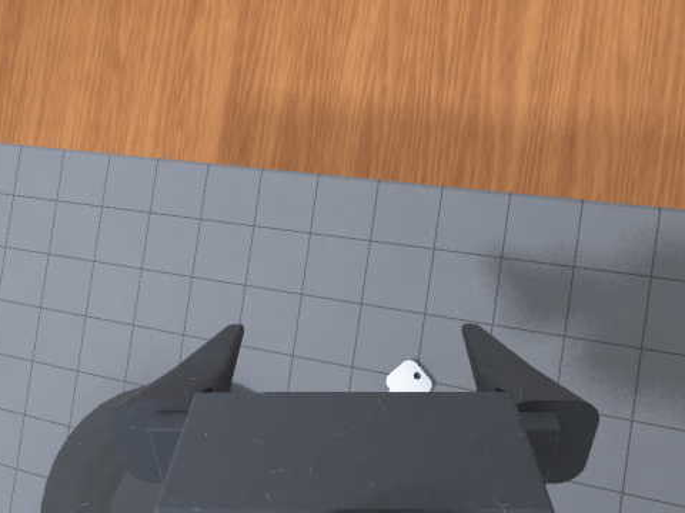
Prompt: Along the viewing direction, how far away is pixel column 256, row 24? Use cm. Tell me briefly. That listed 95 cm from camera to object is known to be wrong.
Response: About 119.3 cm.

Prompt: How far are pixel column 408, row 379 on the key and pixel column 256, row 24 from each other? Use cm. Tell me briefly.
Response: Around 108.8 cm, point to point.

